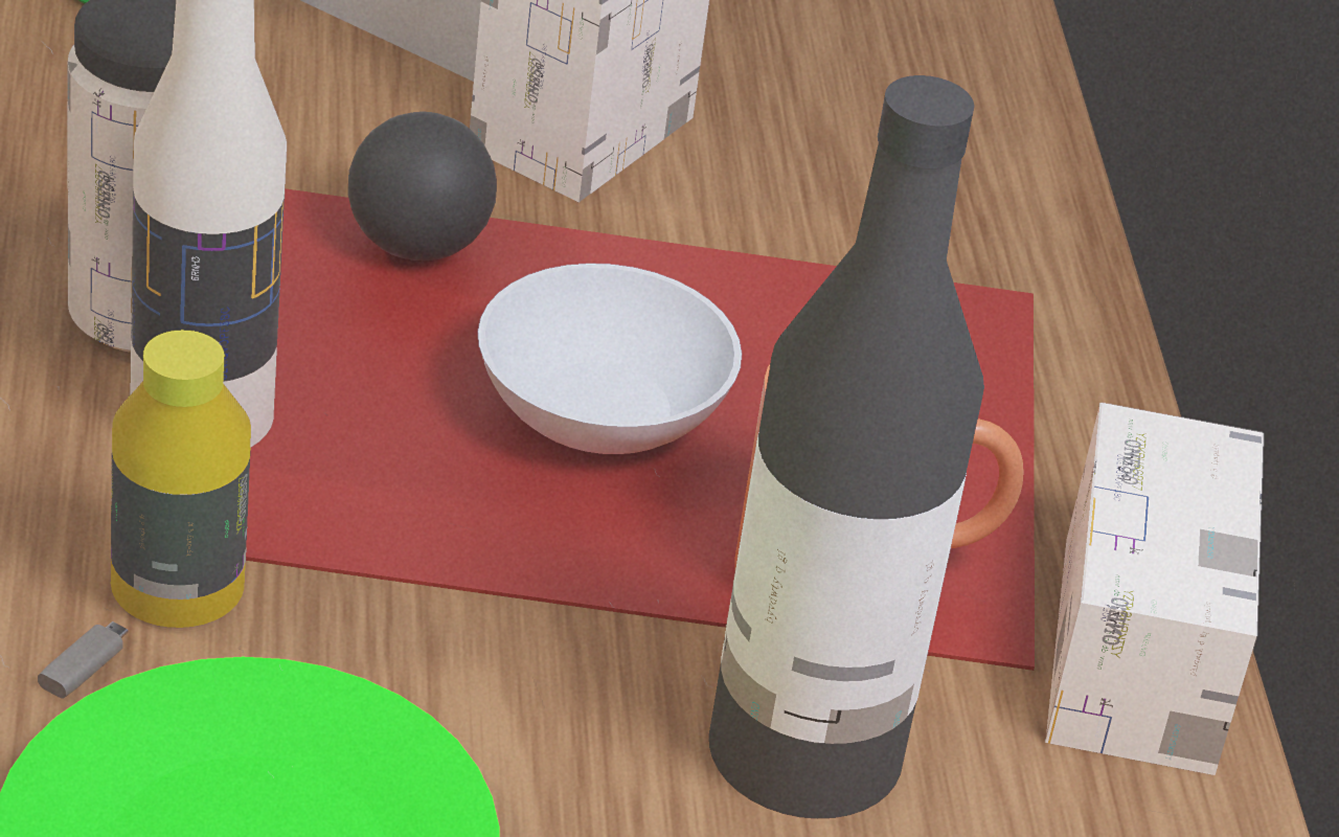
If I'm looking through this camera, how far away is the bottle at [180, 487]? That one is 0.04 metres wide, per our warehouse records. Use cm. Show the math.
Real size ~ 4.0 cm (from the question)
Endpoints: (112, 477), (248, 480)
Apparent size = sqrt((248 - 112)**2 + (480 - 477)**2) = 136 px
Focal length ~ 3360 px
Depth = focal length * real size / apparent size = 3360 * 4.0 / 136 = 98.8 cm
